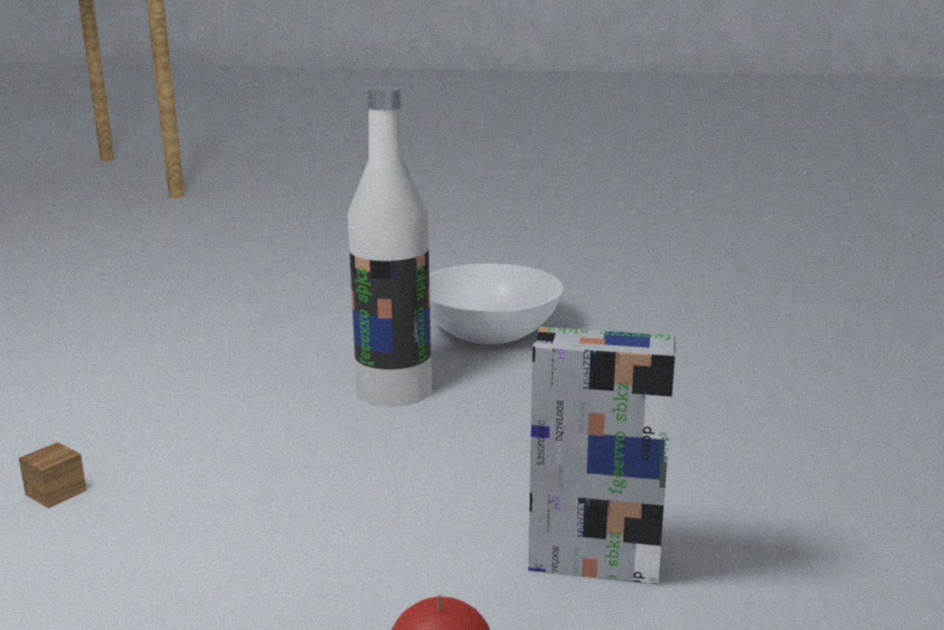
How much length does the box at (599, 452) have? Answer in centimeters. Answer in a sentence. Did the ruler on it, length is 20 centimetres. The true length of the box at (599, 452), not its pixel size, is 20 centimetres.
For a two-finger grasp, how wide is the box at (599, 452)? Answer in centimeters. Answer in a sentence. The width across the box at (599, 452) works out to 10.2 centimetres.
